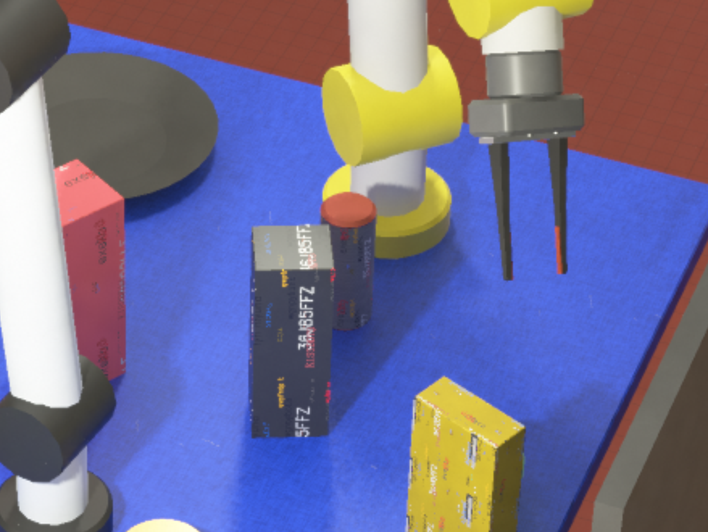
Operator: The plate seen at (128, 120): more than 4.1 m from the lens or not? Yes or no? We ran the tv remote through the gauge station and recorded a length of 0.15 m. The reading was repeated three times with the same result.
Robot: No
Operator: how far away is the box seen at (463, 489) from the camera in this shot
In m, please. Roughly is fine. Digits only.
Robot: 3
